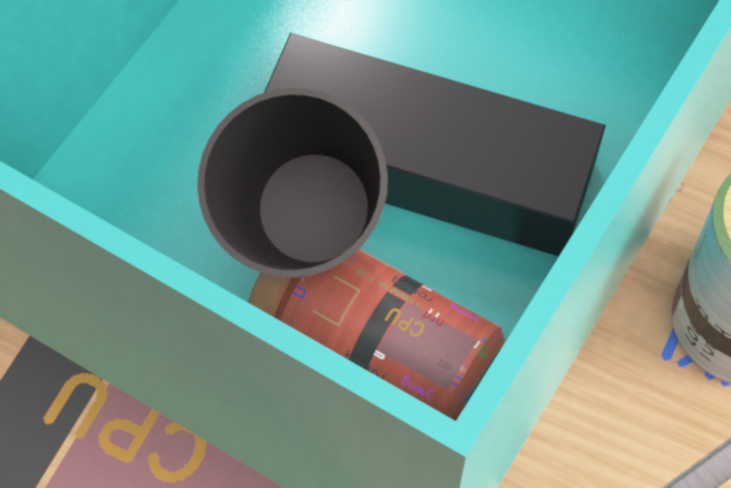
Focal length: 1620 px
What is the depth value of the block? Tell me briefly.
Roughly 816 millimetres from the viewpoint.
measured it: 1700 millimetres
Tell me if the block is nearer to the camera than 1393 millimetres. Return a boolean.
false
